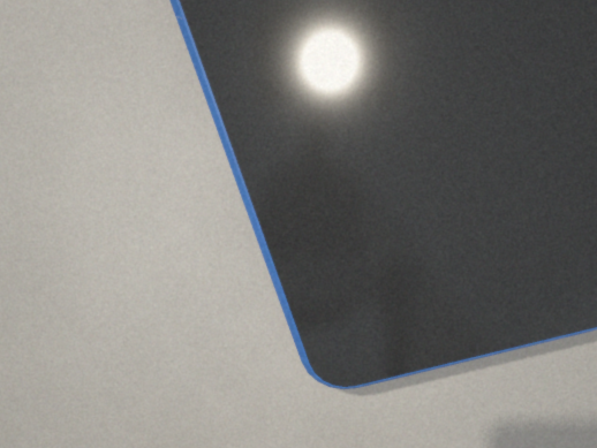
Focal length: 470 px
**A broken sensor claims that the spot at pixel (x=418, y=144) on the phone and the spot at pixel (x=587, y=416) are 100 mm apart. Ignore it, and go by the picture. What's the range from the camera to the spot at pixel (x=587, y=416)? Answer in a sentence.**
The spot at pixel (x=587, y=416) is at a depth of 115 mm.

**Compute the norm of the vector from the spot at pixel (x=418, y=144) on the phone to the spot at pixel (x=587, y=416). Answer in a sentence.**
The spot at pixel (x=418, y=144) on the phone and the spot at pixel (x=587, y=416) are 84 mm apart.

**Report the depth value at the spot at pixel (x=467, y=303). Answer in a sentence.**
The spot at pixel (x=467, y=303) sits 97 mm from the camera.

